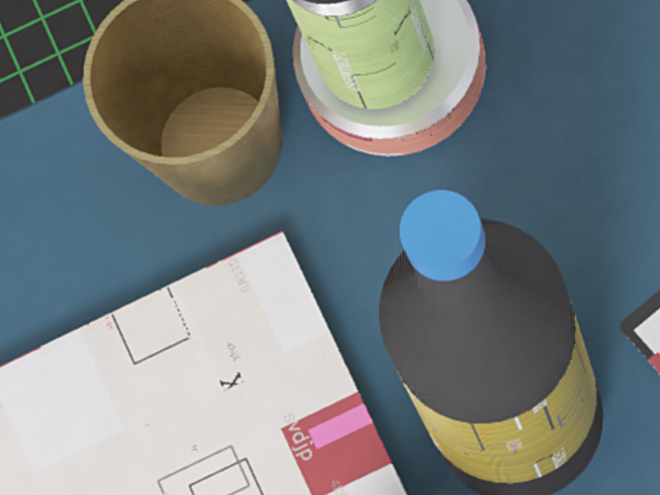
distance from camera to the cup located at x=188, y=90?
1.72 m
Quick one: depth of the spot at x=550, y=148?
1.7 m
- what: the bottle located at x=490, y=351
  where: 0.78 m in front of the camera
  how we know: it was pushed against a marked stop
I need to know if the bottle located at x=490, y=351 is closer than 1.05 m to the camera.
Yes
